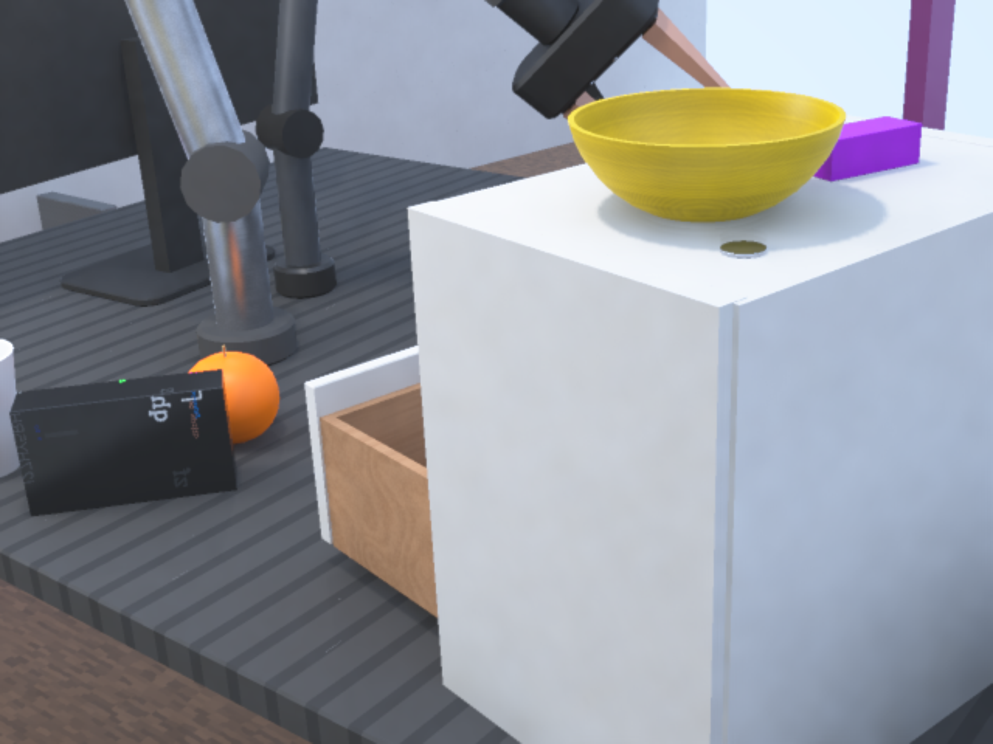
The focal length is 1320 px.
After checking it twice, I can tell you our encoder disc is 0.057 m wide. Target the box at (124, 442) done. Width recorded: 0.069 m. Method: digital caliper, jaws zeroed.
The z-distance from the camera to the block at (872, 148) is 0.506 m.
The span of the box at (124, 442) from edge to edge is 0.069 m.
